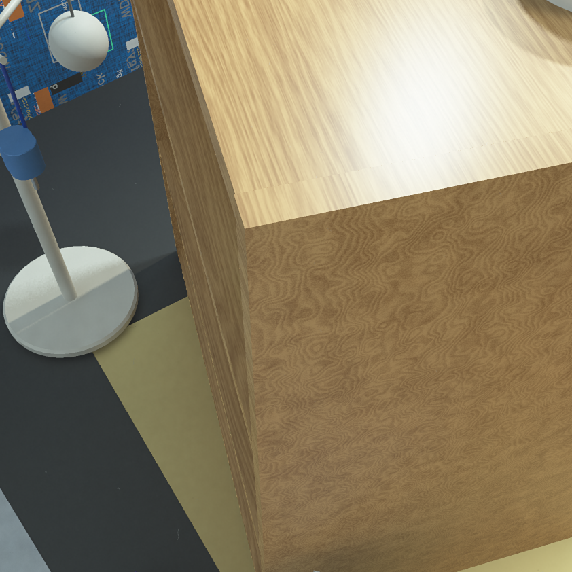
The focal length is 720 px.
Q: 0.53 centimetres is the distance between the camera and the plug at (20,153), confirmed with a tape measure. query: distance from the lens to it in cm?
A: That 0.53 centimetres doesn't fit this picture. I'd estimate 53.5 centimetres.
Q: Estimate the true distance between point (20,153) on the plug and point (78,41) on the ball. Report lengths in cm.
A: 20.1 centimetres
